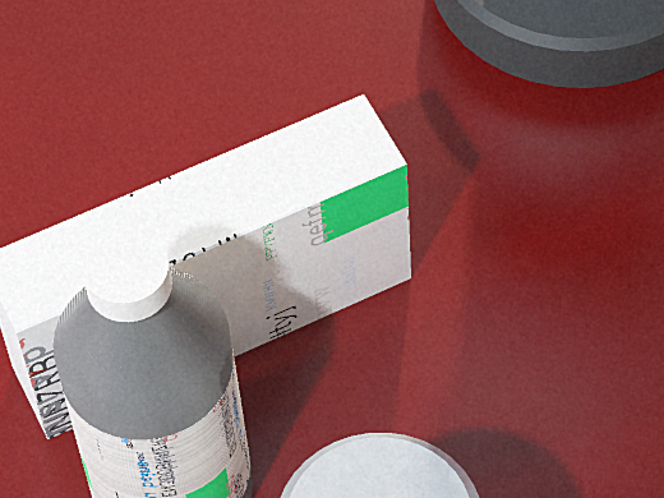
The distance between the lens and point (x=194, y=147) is 1.122 m.
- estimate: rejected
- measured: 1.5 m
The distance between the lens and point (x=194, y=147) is 1.5 m.
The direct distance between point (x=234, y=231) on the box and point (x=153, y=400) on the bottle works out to 0.137 m.
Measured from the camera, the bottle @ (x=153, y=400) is 1.223 m away.
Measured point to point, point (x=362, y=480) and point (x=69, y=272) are 0.207 m apart.
